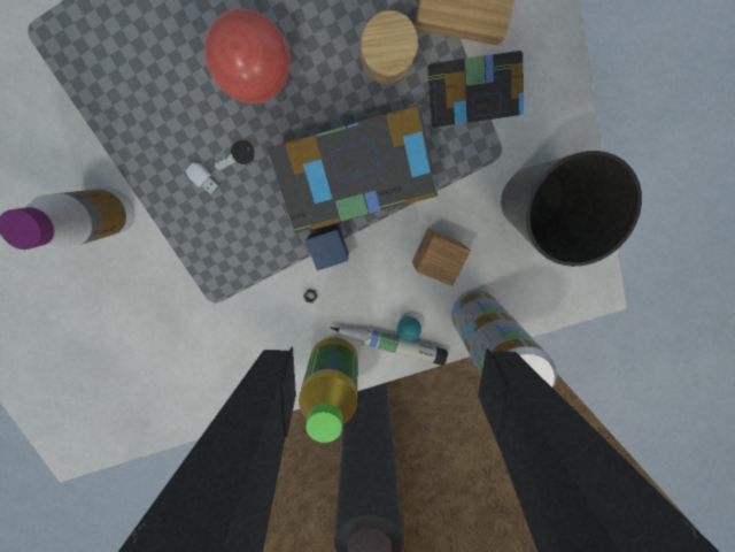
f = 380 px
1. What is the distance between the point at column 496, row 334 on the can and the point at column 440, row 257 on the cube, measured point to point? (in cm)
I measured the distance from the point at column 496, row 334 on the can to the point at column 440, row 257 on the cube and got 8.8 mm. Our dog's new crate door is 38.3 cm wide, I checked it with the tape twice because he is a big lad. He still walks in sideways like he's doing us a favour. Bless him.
About 8.8 cm, going by the photo. Is 8.8 mm a typo?
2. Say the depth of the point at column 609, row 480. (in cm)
6.5 cm
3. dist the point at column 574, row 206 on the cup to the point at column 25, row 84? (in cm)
51.7 cm
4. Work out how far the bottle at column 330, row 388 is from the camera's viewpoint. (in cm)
33.8 cm
